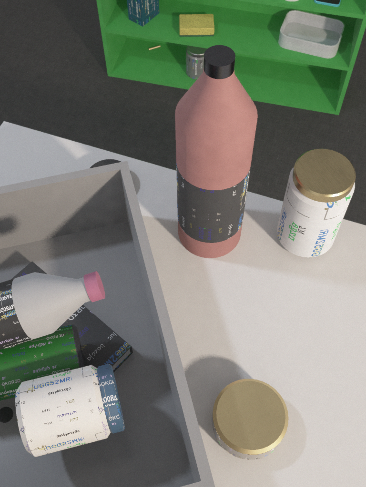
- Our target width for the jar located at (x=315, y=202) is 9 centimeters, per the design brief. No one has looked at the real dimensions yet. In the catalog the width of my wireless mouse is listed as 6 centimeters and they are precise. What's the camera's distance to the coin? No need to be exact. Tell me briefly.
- The scene depth at the coin is 70 centimeters.
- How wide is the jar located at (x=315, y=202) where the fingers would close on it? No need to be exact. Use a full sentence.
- The span of the jar located at (x=315, y=202) from edge to edge is 8 centimeters.
